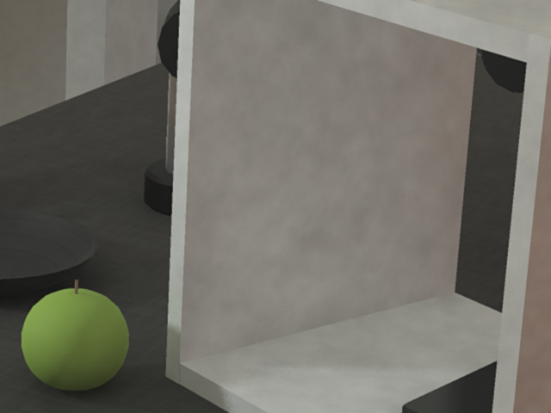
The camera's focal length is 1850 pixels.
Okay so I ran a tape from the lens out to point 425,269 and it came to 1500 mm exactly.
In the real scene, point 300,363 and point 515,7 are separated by 375 mm, point to point.
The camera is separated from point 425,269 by 1500 mm.
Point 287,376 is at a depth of 1345 mm.
